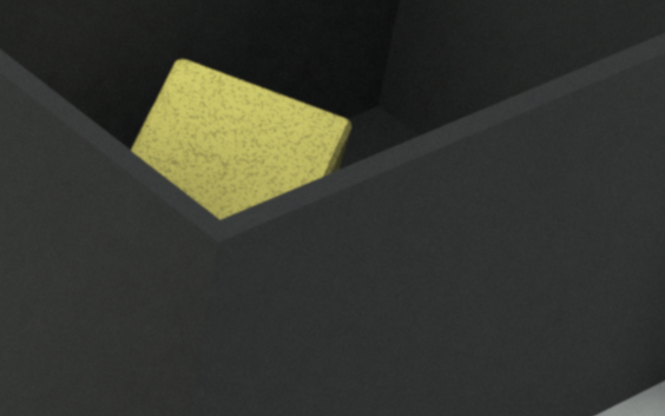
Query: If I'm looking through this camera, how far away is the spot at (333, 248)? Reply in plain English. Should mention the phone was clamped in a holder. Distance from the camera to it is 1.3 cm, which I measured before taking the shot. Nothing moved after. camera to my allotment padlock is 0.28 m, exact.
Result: It looks closer to 1.29 m, so I'd double-check that 1.3 cm.
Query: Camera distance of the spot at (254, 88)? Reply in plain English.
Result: Approximately 1.42 m.
